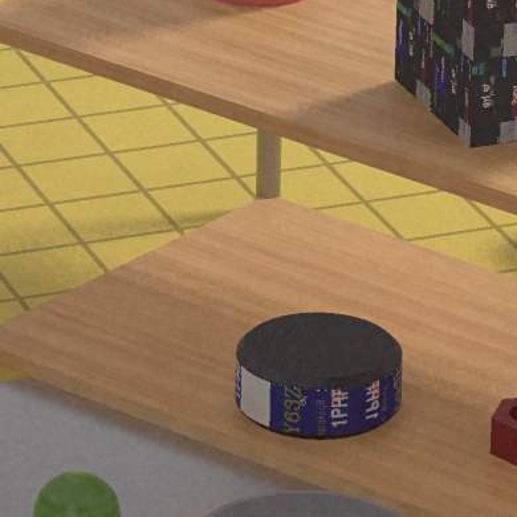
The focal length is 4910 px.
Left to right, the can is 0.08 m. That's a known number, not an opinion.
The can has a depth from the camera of 2.37 m.
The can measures 0.08 m across.
